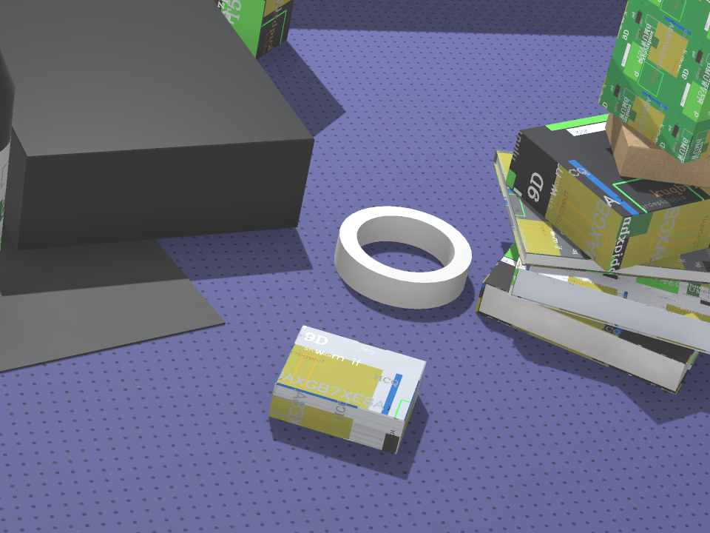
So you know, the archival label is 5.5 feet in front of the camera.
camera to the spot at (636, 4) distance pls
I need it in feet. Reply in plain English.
4.5 feet from the camera.
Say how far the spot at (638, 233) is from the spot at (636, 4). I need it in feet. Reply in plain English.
roughly 0.5 feet
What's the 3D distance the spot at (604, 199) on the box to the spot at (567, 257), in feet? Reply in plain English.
It's about 0.2 feet.
